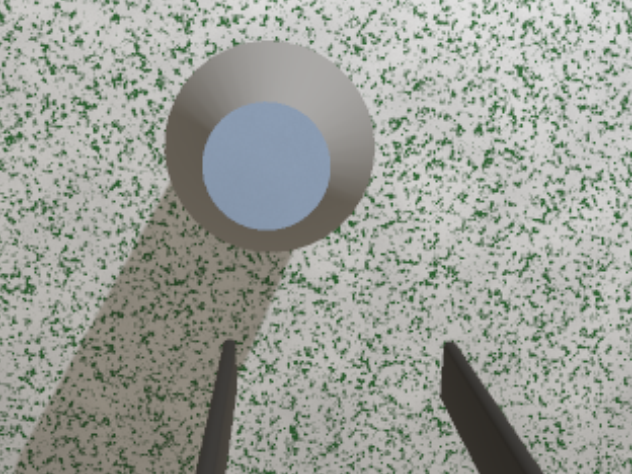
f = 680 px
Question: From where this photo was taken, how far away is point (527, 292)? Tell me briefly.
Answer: 37.1 cm or so.

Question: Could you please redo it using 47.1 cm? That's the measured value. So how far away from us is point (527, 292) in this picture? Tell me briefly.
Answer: 47.1 cm from the camera.

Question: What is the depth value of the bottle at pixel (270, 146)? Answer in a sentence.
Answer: The camera is 20.1 cm from the bottle at pixel (270, 146).

